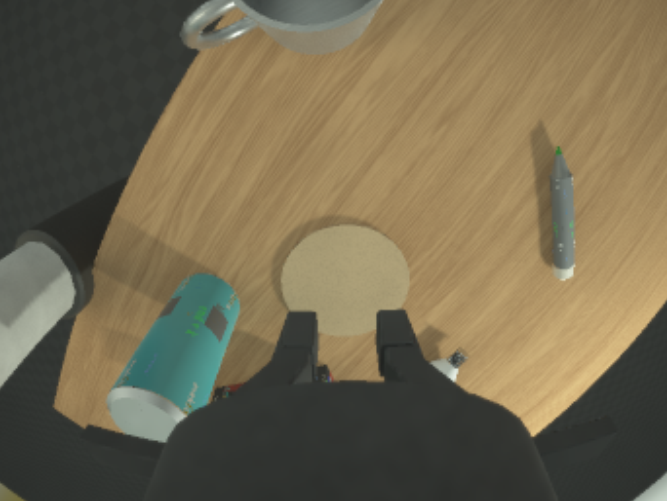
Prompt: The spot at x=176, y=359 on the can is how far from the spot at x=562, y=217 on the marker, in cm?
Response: 28.1 cm

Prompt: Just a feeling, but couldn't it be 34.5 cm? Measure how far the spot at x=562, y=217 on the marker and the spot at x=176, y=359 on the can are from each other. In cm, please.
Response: 28.1 cm

